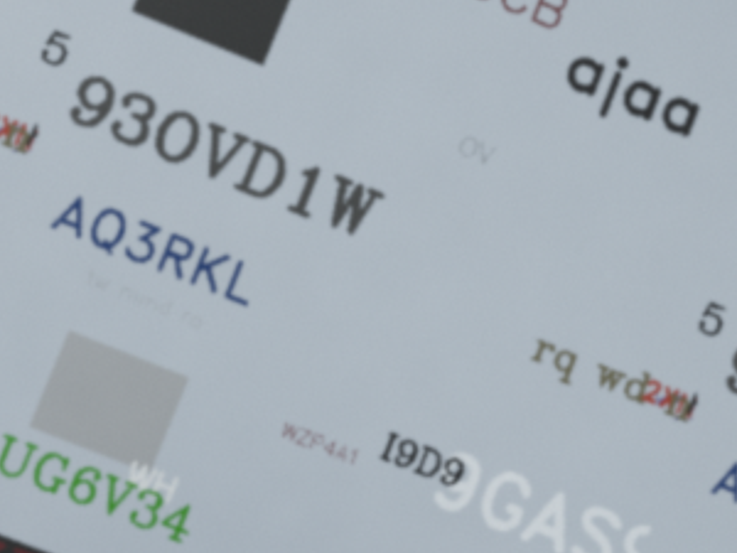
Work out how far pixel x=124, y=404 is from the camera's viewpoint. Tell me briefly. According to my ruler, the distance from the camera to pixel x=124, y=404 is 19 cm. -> The stated value is 19 cm.
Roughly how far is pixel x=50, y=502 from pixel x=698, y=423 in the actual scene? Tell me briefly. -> Straight line: 10 cm.
